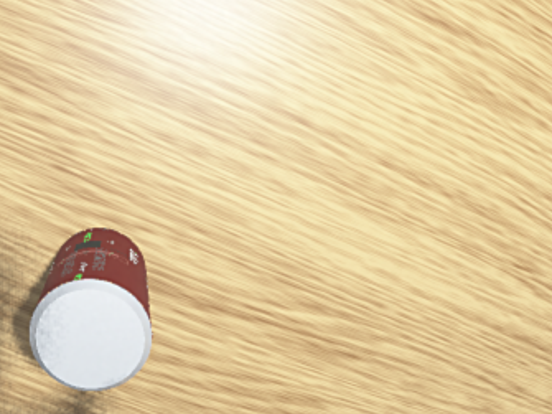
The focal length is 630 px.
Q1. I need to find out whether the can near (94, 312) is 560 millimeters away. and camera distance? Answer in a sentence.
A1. I'd estimate 313 millimeters.

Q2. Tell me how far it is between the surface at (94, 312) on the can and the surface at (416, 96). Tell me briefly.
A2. approx 281 millimeters

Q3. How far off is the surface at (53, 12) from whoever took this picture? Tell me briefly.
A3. Close to 388 millimeters.

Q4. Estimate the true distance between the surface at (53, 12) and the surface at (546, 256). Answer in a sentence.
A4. It comes to 440 millimeters.

